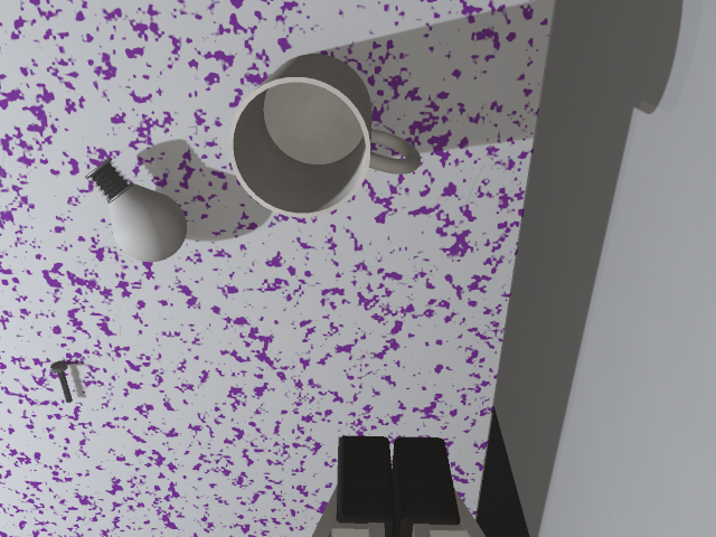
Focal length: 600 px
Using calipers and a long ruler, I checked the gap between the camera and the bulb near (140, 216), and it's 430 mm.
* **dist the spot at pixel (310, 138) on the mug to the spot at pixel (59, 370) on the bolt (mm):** 313
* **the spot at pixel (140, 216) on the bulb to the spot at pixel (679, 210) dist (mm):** 376
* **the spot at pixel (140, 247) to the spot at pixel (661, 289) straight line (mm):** 377
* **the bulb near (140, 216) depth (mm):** 430
